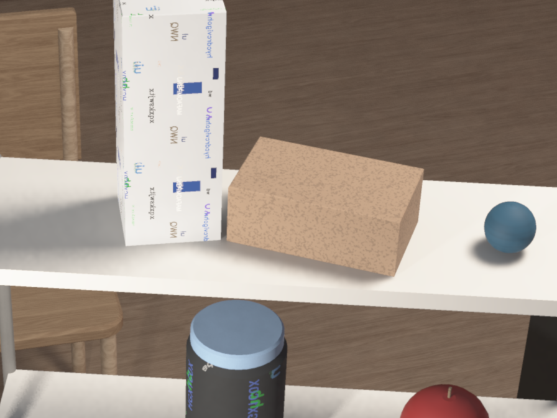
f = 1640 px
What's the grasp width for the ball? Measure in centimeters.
Around 3.9 cm

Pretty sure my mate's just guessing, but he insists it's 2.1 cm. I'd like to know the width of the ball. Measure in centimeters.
Around 3.9 cm

